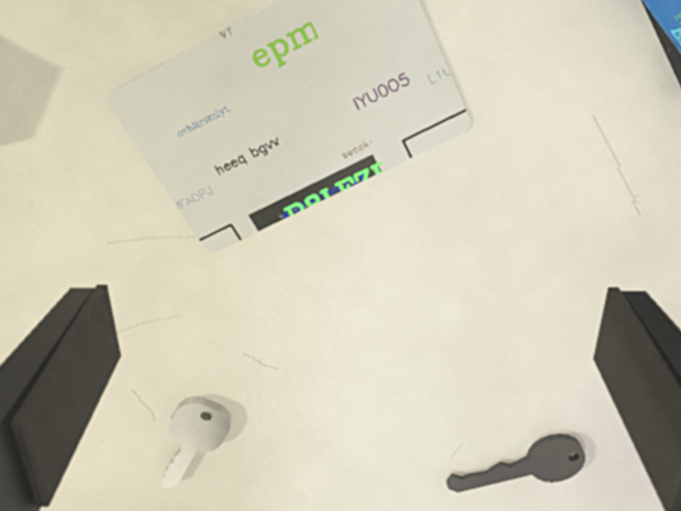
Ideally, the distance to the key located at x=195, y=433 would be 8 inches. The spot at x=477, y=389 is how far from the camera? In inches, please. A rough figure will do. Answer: 9
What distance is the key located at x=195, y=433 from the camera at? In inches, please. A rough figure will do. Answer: 10
